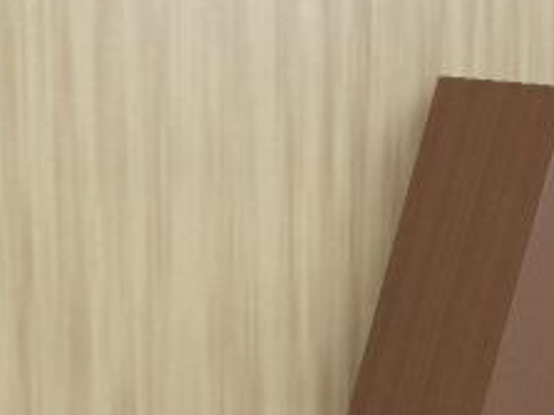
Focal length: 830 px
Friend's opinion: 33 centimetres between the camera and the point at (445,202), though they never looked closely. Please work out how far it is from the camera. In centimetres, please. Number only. 26.5
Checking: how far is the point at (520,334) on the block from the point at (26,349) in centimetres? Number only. 14.7
